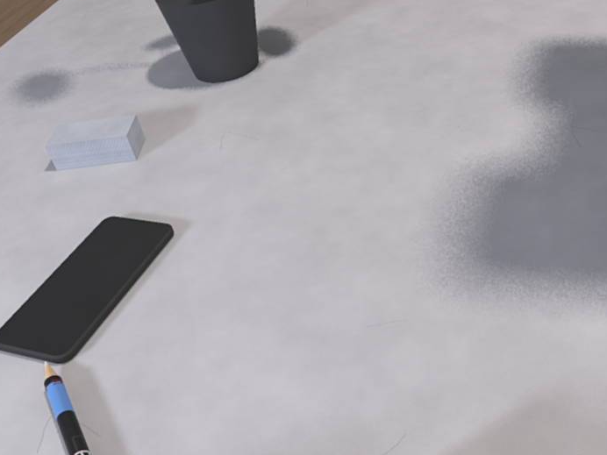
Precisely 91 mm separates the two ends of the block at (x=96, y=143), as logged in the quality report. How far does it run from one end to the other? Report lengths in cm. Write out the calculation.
Actual size = 9.1 cm (your figure)
So the length is 9.1 cm.
